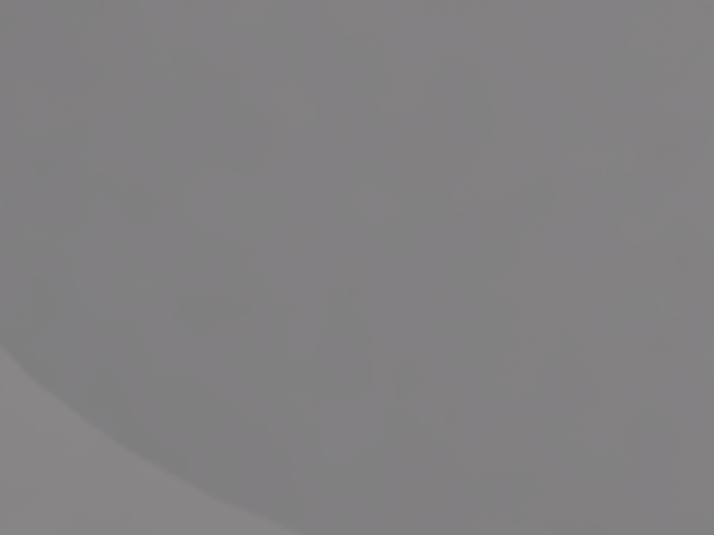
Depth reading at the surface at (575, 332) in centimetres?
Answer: 21
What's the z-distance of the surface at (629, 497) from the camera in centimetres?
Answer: 22.4
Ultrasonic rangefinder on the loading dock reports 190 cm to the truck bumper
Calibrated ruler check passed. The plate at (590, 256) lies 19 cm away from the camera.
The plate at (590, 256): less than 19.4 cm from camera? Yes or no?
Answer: Yes
